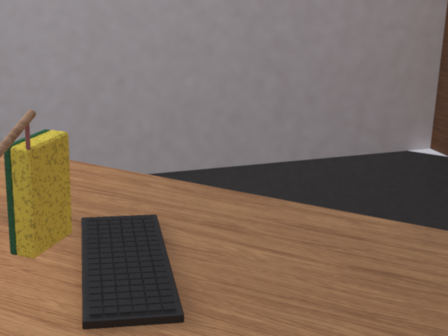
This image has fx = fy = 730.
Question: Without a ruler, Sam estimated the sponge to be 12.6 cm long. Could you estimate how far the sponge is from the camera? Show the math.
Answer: True size ≈ 10.4 cm
Endpoints: (35, 132), (40, 254)
Size in the image = √((40 - 35)² + (254 - 132)²) = 122 px
Distance = focal length · true size / size in the image = 730 · 10.4 / 122 = 62.2 cm
